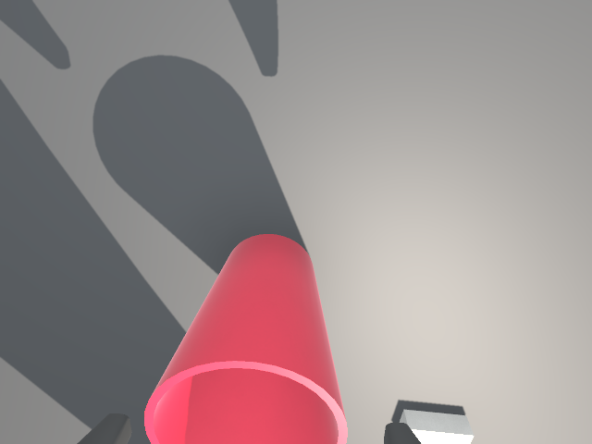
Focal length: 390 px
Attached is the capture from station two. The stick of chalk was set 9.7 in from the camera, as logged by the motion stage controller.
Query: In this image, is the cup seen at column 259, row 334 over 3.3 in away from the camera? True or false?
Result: true
